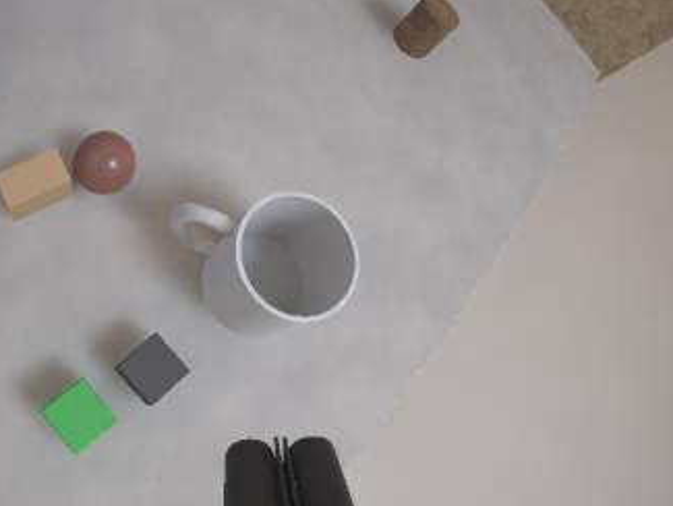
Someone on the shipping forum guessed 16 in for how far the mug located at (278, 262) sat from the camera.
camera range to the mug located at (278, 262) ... 14.6 in
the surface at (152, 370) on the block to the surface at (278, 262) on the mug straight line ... 4.9 in
